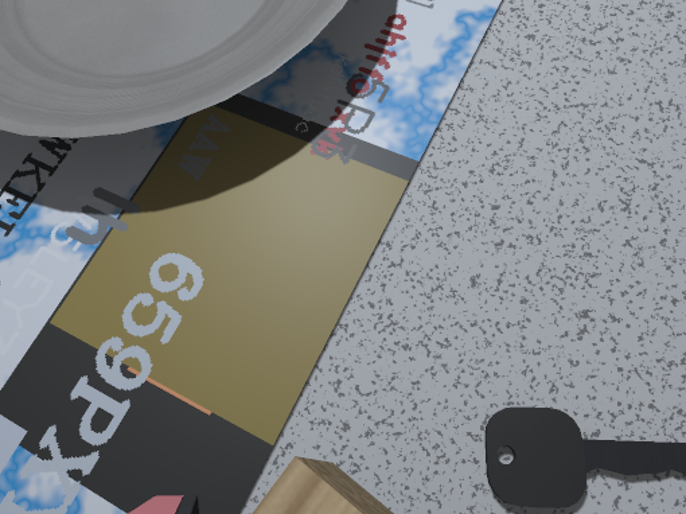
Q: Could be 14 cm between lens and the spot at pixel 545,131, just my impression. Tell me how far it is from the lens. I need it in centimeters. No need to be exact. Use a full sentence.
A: The spot at pixel 545,131 has a depth from the camera of 15 cm.
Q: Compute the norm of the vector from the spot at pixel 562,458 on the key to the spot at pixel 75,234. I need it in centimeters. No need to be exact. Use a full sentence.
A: From the spot at pixel 562,458 on the key to the spot at pixel 75,234 it is 14 cm.
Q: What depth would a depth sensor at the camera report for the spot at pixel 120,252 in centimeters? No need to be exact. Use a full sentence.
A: The spot at pixel 120,252 has a depth from the camera of 15 cm.
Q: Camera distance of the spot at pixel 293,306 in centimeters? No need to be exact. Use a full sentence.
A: The camera depth at the spot at pixel 293,306 is 14 cm.
